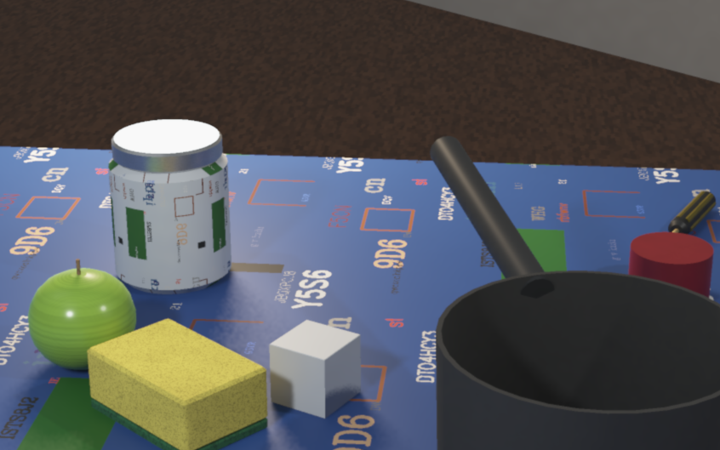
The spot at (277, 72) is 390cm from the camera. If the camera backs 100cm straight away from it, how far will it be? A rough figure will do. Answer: 490cm
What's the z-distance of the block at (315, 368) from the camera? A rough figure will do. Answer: roughly 81cm
